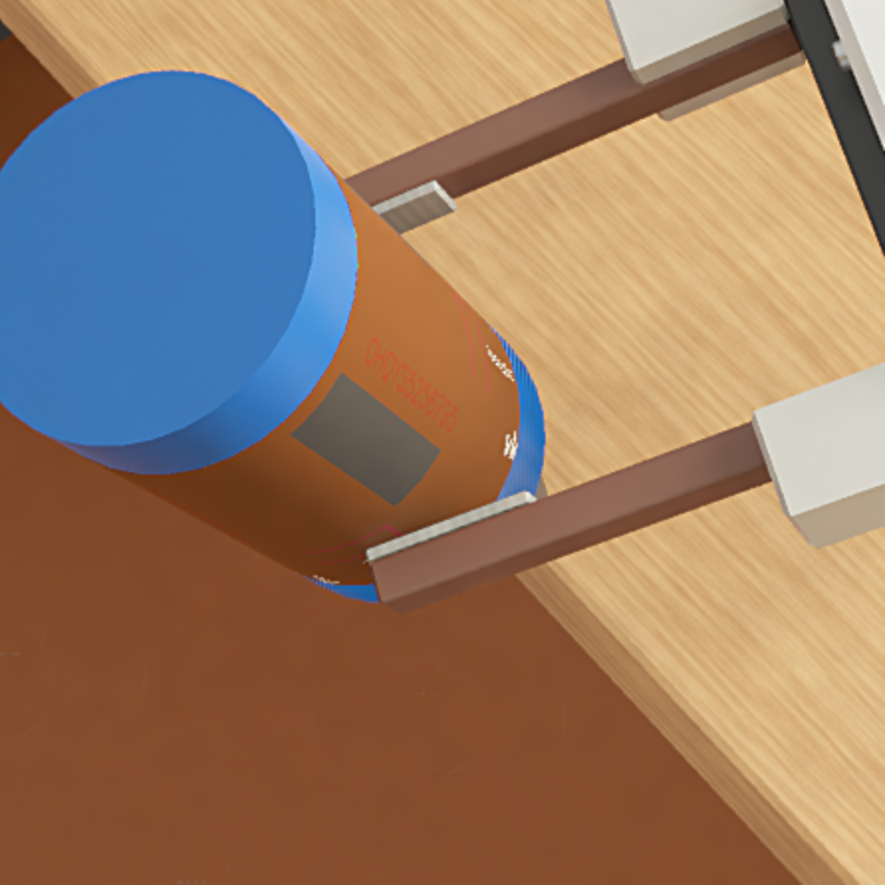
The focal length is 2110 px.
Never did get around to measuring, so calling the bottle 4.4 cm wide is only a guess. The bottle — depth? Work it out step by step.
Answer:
Actual size ≈ 5.5 cm
Edges: (127, 478), (381, 219)
Size in pixels = sqrt((381 - 127)^2 + (478 - 219)^2) = 363 px
Distance from the camera = focal length * actual size / size in pixels = 2110 * 5.5 / 363 = 32.0 cm
